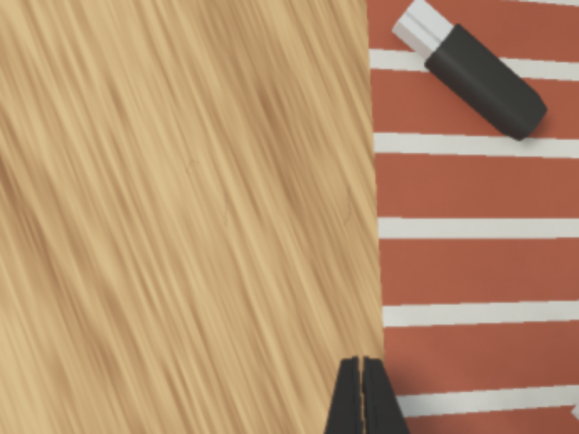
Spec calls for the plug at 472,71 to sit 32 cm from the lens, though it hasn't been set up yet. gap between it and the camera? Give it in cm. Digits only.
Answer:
20.8
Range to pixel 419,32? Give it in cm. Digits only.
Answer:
21.1
